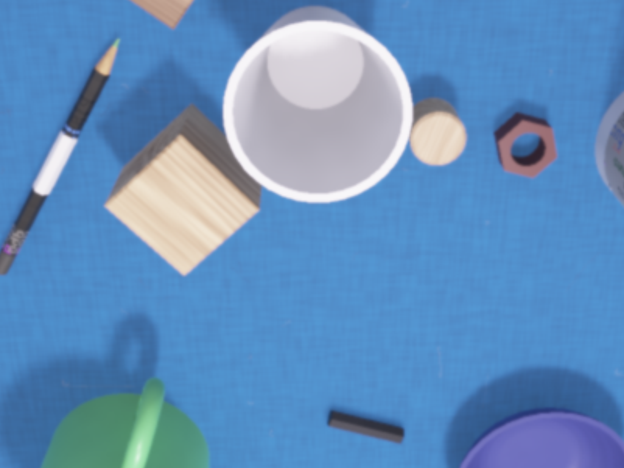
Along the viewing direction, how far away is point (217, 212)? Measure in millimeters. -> Approximately 401 mm.
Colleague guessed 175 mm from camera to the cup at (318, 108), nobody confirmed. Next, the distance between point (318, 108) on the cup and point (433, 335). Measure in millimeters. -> Approximately 139 mm.
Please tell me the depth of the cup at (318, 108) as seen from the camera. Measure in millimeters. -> Approximately 426 mm.
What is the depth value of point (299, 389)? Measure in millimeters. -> Approximately 497 mm.
